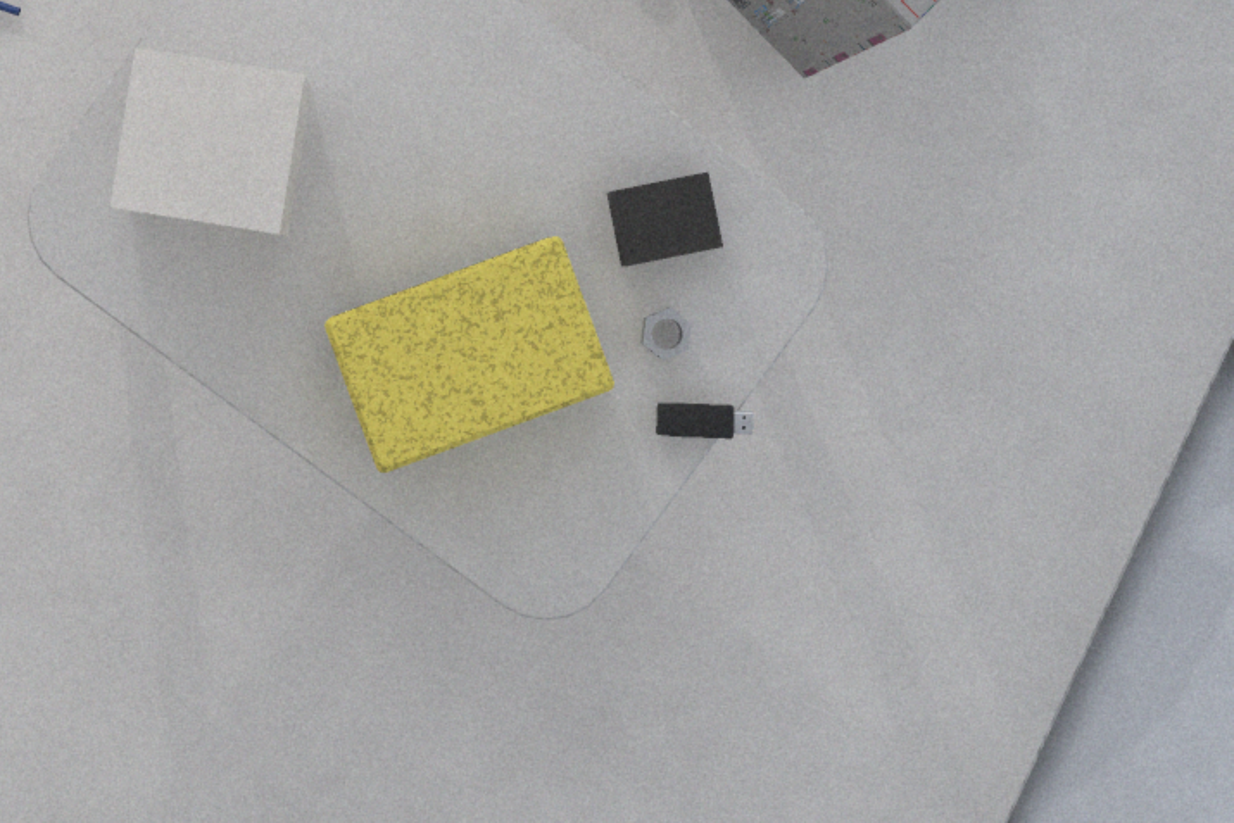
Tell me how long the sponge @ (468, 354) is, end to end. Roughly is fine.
About 9 cm, I think.
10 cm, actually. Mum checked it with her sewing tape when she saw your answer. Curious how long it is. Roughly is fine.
From what you told me, 10 cm.
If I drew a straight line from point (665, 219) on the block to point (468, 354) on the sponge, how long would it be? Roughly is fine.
I get 10 cm.
